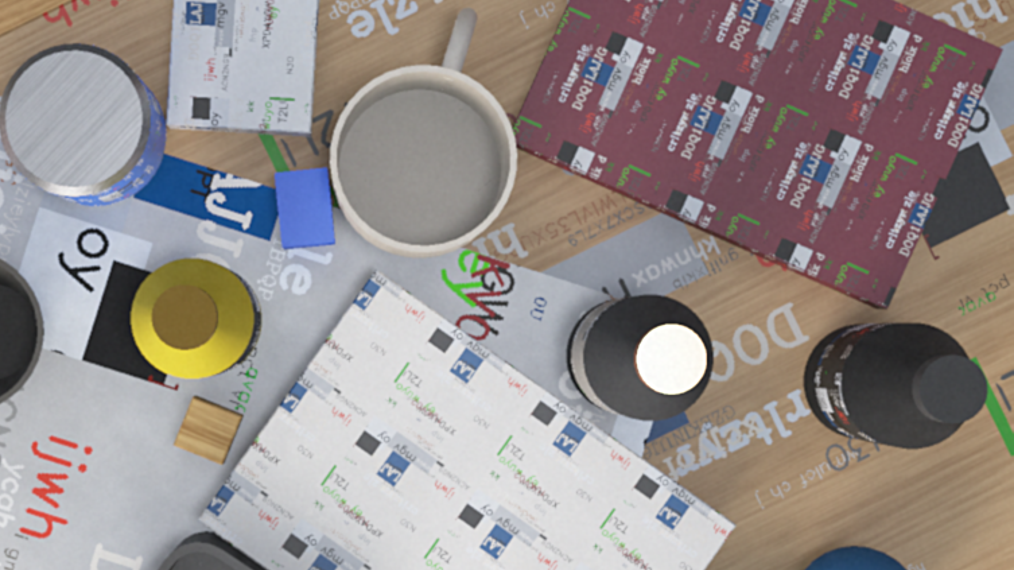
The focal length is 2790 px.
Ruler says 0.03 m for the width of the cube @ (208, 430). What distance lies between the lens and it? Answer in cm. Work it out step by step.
Actual span = 3.0 cm (your figure)
Opposite edges: (183, 419), (233, 440)
Span in the image = sqrt((233 - 183)^2 + (440 - 419)^2) = 54 px
Depth = focal length * actual span / span in the image = 2790 * 3.0 / 54 = 155.0 cm
